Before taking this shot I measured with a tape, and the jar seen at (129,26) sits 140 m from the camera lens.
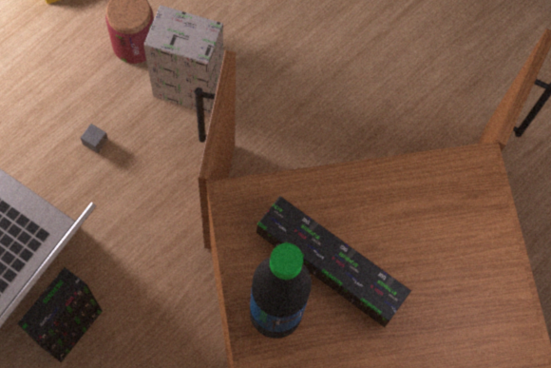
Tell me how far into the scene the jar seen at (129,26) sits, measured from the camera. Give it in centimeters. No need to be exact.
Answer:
That 140 m doesn't fit this picture. I'd estimate 145 centimetres.
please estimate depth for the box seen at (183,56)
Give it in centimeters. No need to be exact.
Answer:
137 centimetres
